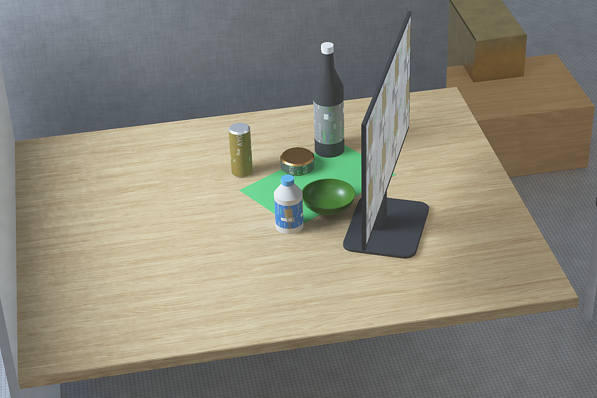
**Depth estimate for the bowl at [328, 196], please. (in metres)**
3.17 m.

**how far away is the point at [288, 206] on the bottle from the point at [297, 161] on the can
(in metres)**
0.26 m.

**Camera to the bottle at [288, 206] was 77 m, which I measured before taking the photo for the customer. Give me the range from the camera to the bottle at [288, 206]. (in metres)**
That 77 m doesn't fit this picture. I'd estimate 3.01 m.

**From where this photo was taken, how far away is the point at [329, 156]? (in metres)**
3.32 m.

